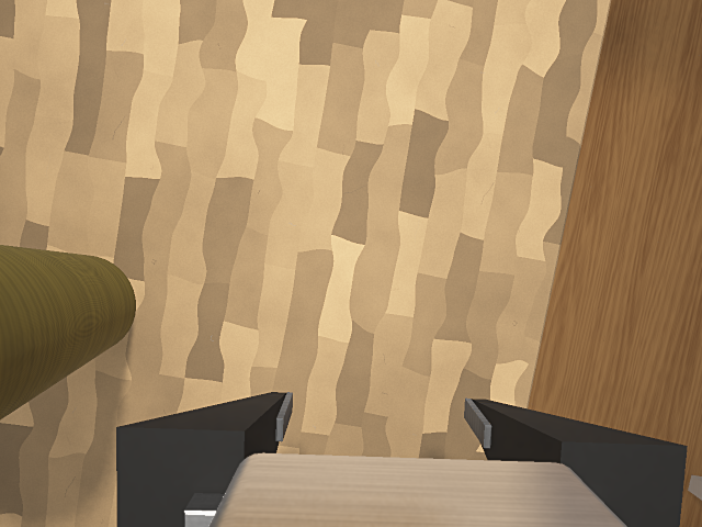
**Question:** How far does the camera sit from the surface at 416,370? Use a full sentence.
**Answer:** The surface at 416,370 sits 0.216 metres from the camera.

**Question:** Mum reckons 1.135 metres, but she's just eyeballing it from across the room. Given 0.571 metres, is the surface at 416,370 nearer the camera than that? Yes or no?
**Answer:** yes

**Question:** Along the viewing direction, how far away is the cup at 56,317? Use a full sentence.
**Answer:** The cup at 56,317 is at a depth of 0.145 metres.

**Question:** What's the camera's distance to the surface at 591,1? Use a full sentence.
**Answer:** The camera sees the surface at 591,1 at a depth of 0.205 metres.

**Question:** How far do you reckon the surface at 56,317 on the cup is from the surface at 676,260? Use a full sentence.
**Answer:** The straight-line distance between the surface at 56,317 on the cup and the surface at 676,260 is 1.268 metres.

